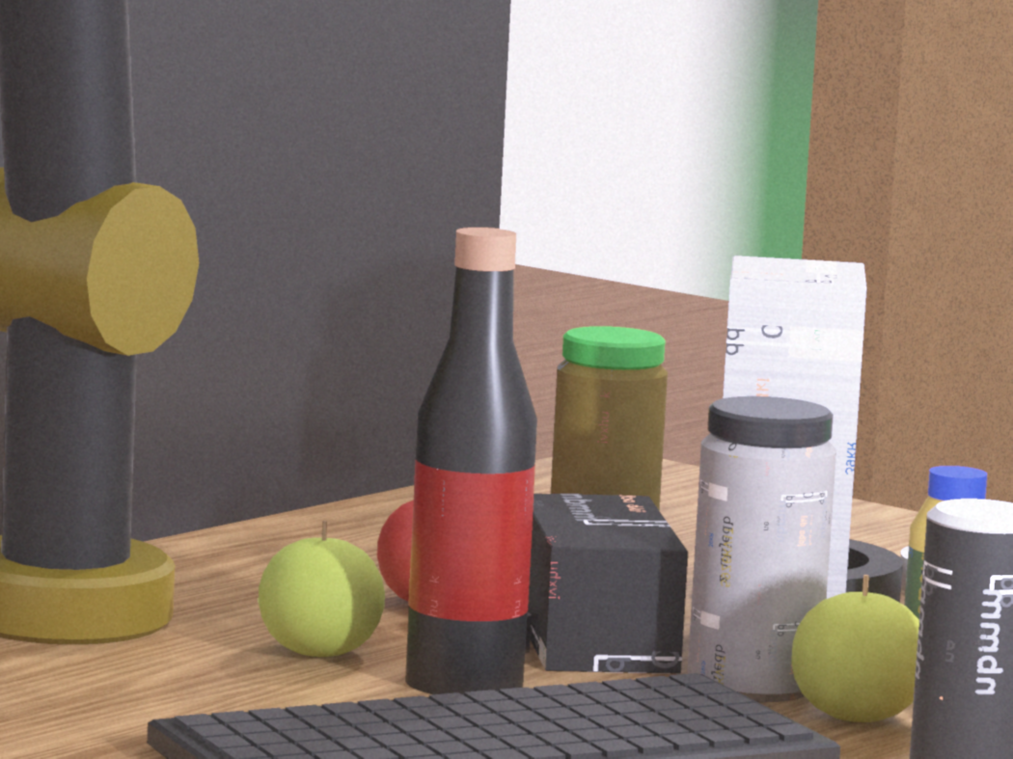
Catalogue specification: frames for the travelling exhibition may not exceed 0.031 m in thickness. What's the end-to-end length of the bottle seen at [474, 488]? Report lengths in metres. I'd say 0.23 meters.
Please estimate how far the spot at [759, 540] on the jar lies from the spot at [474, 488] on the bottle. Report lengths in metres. It's about 0.15 meters.
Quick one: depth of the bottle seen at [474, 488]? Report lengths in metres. Roughly 1.93 meters from the viewpoint.
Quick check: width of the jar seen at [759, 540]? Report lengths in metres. 0.07 meters or so.
